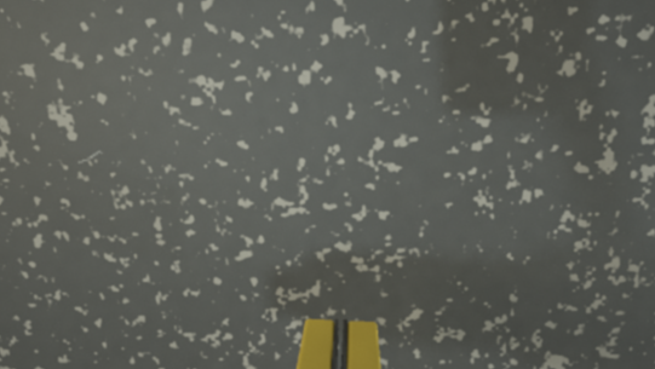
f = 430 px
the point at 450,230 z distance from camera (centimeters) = 13.4
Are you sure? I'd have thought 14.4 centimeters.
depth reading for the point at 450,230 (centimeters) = 13.4
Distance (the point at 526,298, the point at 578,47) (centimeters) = 7.9
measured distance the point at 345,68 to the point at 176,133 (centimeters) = 5.5
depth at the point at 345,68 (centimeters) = 12.3
